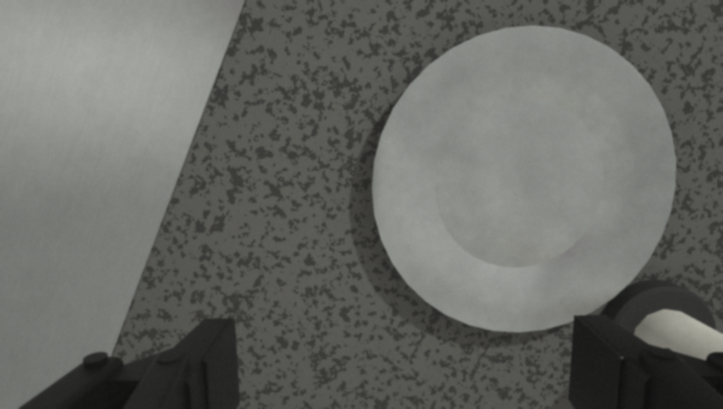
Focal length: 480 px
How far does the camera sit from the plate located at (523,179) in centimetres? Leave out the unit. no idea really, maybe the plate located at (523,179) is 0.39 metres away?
37.5

